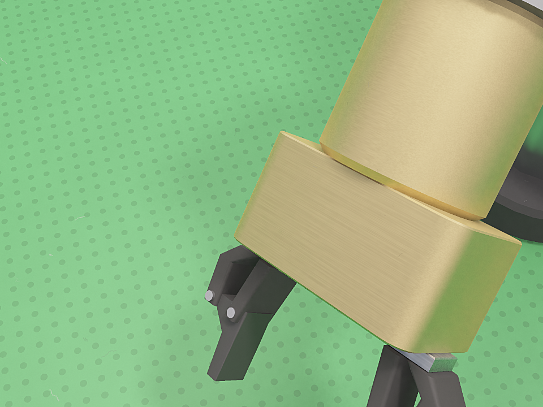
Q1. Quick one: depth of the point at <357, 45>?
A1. Approximately 62.9 centimetres.

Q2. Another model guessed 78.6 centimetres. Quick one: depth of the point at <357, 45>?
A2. Approximately 62.9 centimetres.

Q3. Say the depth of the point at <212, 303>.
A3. Approximately 32.4 centimetres.

